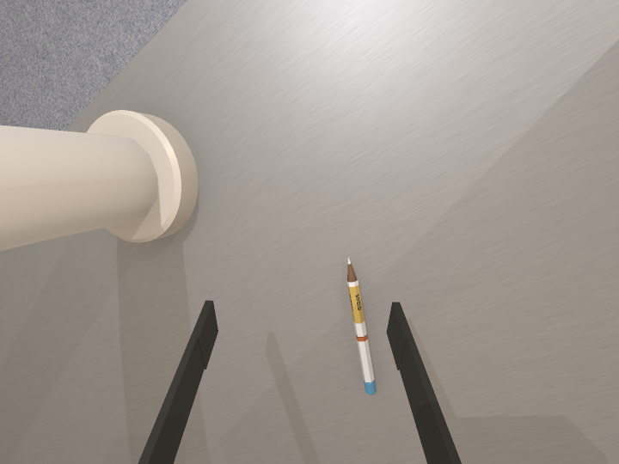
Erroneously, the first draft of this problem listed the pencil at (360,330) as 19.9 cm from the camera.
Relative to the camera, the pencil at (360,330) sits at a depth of 19.5 cm.
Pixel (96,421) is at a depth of 30.8 cm.
